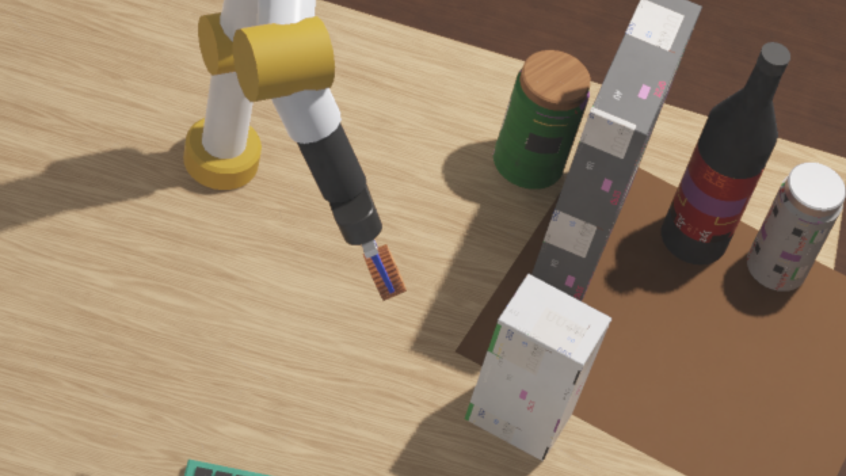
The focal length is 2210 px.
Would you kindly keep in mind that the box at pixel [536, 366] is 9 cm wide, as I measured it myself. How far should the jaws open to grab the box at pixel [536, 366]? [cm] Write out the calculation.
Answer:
Real span = 9.0 cm (your figure)
So the width is 9.0 cm.
